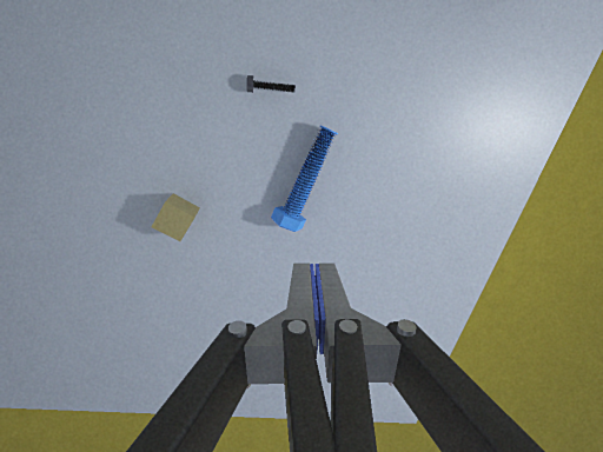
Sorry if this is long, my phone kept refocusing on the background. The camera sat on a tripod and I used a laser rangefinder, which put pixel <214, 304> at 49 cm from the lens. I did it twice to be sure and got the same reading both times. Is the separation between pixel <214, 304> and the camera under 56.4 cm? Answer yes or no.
yes
